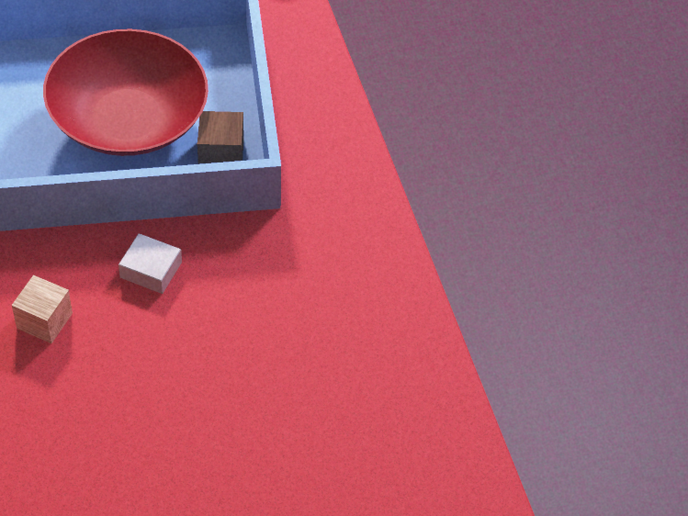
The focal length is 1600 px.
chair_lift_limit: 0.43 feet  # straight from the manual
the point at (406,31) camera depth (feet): 9.8
